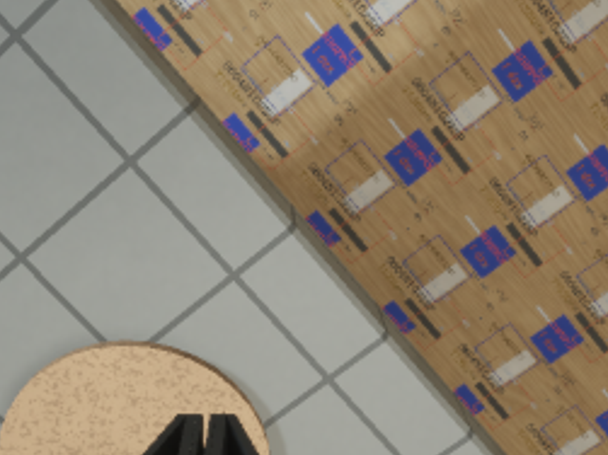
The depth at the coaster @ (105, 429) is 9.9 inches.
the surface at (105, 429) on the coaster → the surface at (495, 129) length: 42.2 inches.
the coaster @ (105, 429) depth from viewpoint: 9.9 inches.
